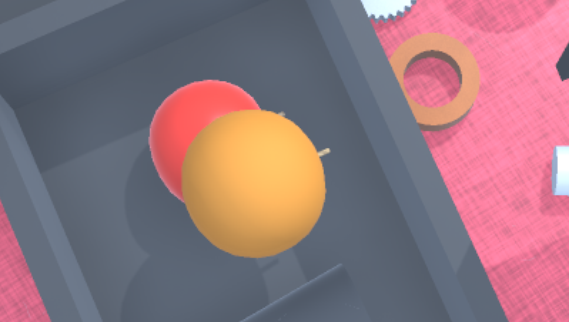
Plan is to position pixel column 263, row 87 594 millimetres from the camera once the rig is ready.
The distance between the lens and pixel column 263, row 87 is 1042 millimetres.
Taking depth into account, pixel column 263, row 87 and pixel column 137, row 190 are 89 millimetres apart.
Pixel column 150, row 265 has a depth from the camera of 1027 millimetres.
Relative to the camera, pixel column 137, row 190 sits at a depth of 1034 millimetres.
